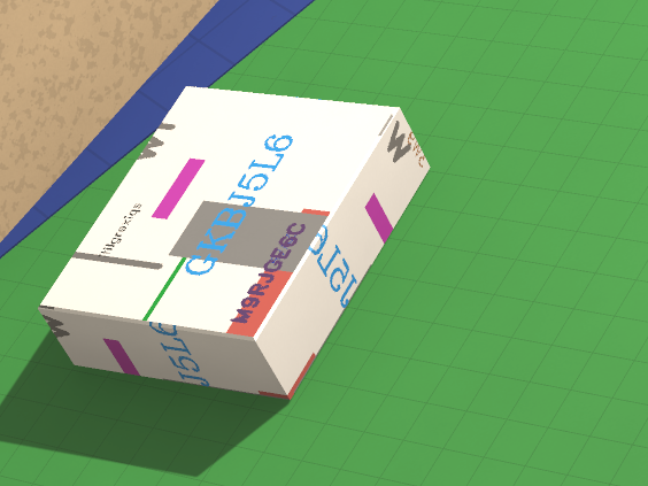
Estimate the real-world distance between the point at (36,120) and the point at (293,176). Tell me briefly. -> Somewhere around 10.9 centimetres.
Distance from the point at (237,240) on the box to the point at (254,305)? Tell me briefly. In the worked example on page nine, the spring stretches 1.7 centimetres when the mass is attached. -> Close to 2.9 centimetres.
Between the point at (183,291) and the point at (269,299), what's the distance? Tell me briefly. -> The distance is about 2.9 centimetres.
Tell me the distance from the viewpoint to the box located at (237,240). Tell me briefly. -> Approximately 95.5 centimetres.
